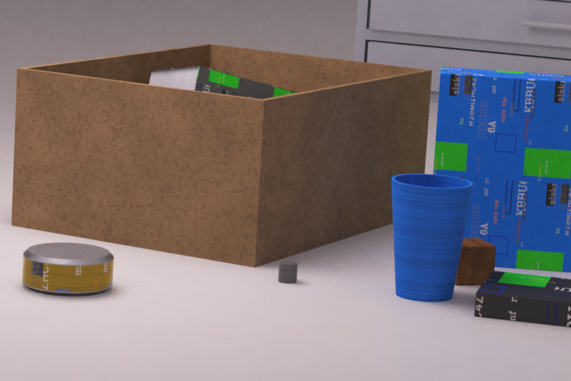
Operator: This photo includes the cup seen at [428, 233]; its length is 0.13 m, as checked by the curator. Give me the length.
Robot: 0.13 m.
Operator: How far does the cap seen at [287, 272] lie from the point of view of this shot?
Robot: 2.08 m.
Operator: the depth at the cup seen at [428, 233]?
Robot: 2.02 m.
